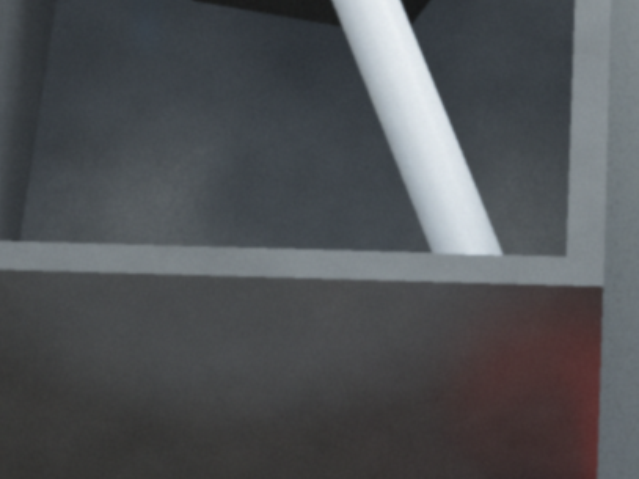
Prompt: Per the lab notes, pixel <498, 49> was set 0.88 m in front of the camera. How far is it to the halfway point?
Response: 0.44 m

